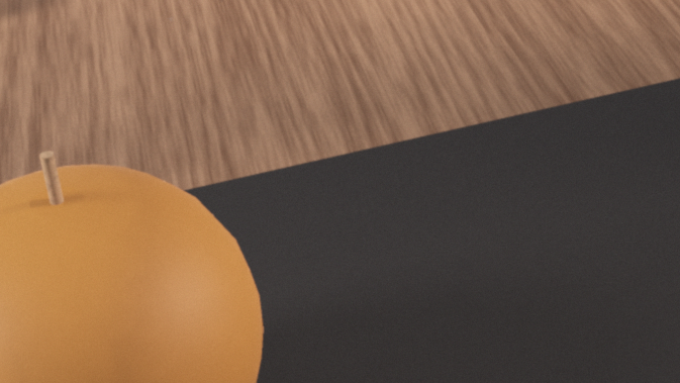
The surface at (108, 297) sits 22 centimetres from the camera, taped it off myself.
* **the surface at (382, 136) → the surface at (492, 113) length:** 3.2 centimetres
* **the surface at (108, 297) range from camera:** 22 centimetres
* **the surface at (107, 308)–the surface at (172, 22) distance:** 21.9 centimetres
